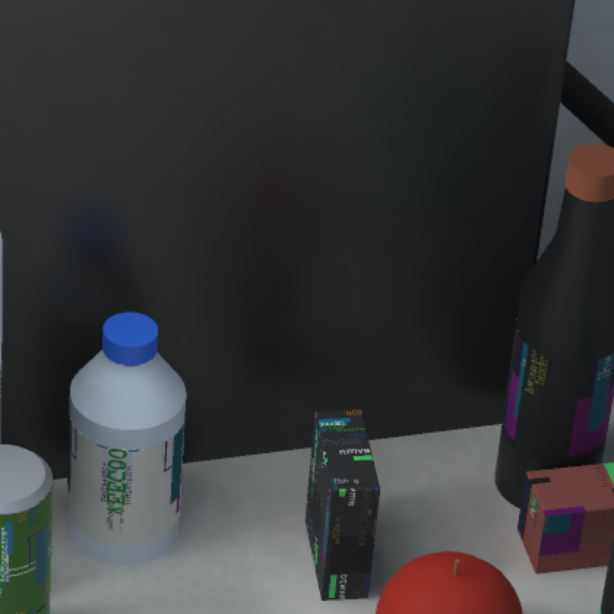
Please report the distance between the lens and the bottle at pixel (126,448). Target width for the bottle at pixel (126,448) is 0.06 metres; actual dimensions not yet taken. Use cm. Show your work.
True size ≈ 6.3 cm
Edge pixels: (70, 437), (184, 440)
Size in the image = √((184 - 70)² + (440 - 437)²) = 114 px
Focal length ≈ 3160 px
Depth = focal length × true size / size in the image = 3160 × 6.3 / 114 = 174.6 cm
